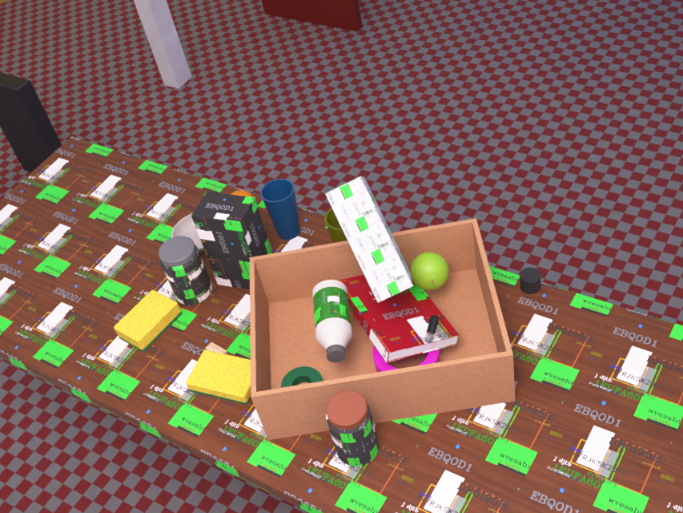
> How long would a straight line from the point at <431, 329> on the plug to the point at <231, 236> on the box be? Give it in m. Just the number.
0.4
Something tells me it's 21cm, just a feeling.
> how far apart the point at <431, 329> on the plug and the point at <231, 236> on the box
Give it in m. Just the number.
0.4
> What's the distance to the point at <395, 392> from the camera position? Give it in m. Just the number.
1.39
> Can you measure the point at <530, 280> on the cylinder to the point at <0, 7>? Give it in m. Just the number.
3.57
